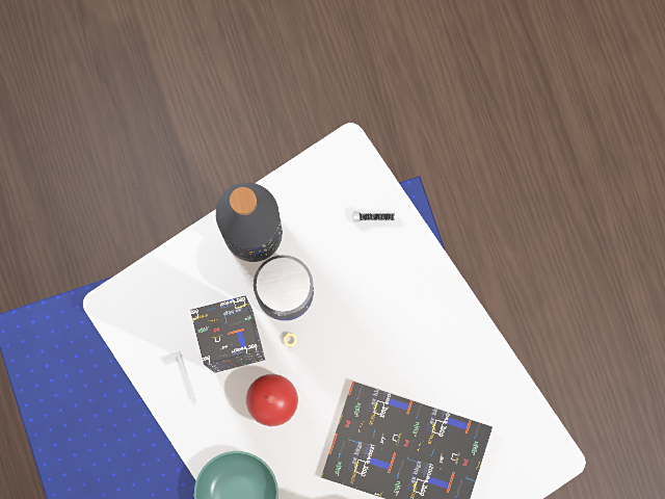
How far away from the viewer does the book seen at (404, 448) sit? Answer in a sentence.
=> Its depth is about 229 cm.
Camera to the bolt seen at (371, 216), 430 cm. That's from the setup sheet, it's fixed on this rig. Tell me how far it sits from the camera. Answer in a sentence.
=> It's 430 cm away.
